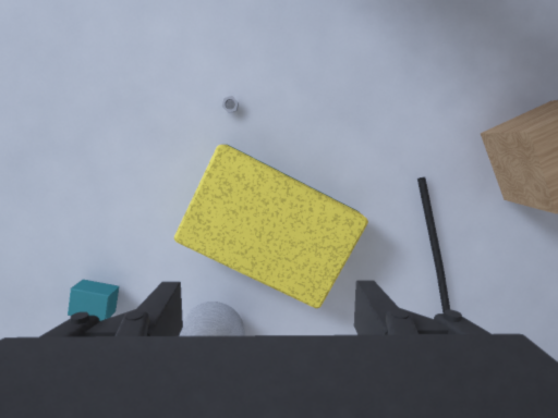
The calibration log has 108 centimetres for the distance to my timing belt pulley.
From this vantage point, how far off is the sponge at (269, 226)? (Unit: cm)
24 centimetres
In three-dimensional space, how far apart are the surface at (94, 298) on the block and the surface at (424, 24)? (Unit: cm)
28 centimetres
